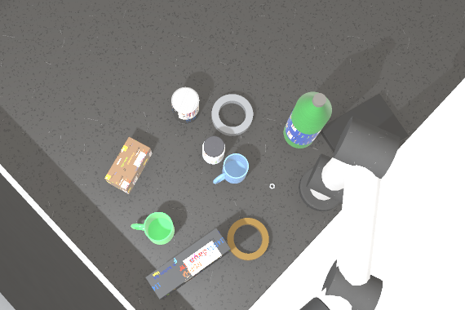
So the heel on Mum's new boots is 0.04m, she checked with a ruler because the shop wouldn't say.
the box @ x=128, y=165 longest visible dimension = 0.13m
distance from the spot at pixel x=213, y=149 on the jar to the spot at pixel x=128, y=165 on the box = 0.23m
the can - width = 0.07m
